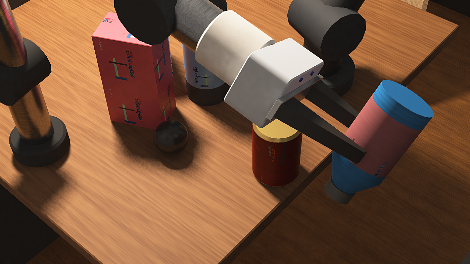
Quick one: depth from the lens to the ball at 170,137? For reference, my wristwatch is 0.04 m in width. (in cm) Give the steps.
Physical size ≈ 5.5 cm
Edges: (153, 137), (188, 137)
Size in the image = 188 − 153 = 35 px
Focal length ≈ 630 px
Depth = focal length × physical size ÷ size in the image = 630 × 5.5 ÷ 35 = 99.0 cm
